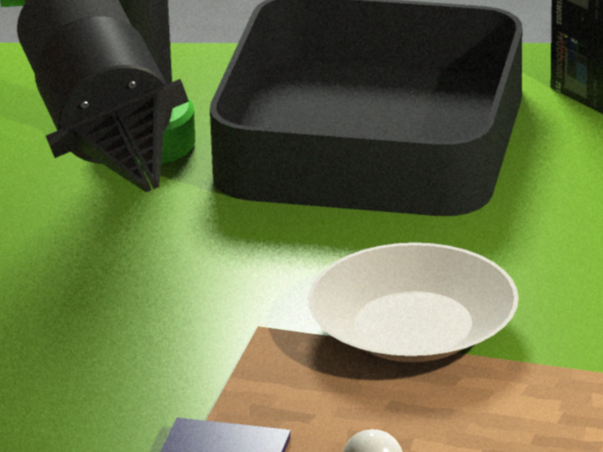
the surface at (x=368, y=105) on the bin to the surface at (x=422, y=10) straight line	0.1 metres
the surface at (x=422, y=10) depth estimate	2.7 metres
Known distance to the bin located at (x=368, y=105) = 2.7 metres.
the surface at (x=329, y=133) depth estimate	2.5 metres
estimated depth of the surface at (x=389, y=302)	2.4 metres
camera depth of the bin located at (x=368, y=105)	2.7 metres
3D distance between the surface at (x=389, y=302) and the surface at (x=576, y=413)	0.2 metres
